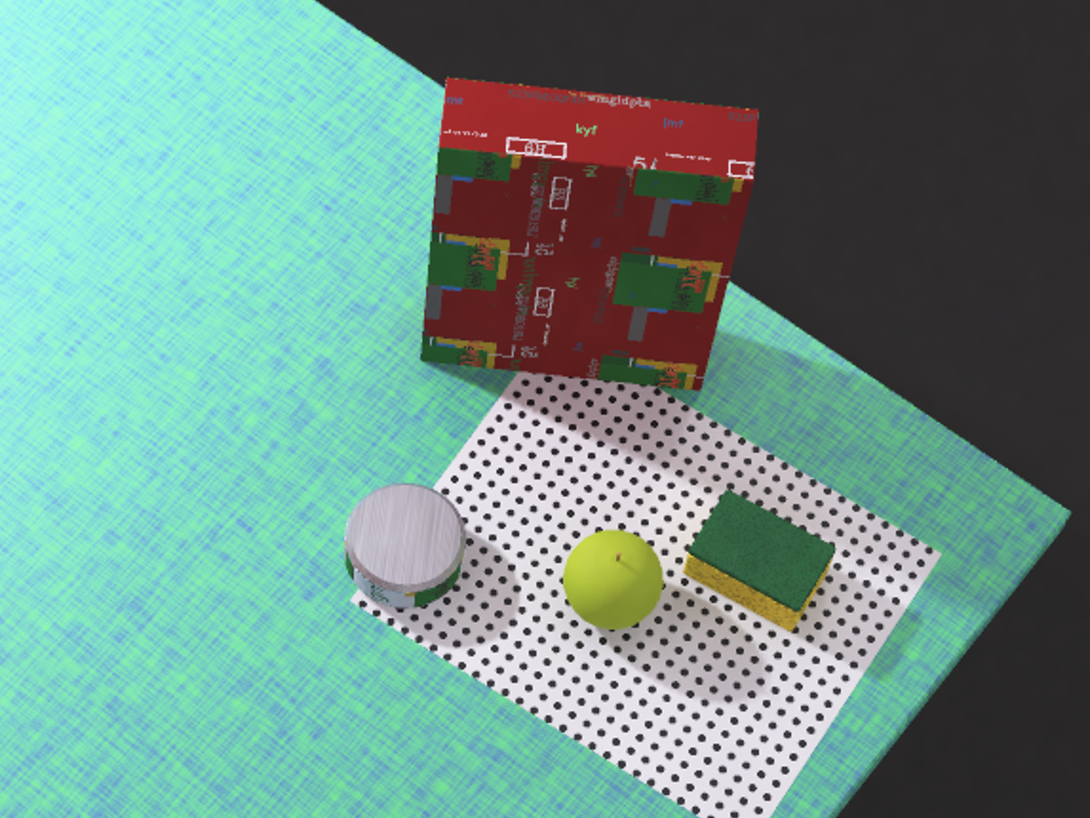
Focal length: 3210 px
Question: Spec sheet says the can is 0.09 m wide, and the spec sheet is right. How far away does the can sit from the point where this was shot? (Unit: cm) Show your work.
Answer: True size = 9.0 cm (given)
Endpoints: (345, 545), (465, 545)
Size in the image = 465 - 345 = 120 px
Distance from the camera = focal length * true size / size in the image = 3210 * 9.0 / 120 = 240.8 cm
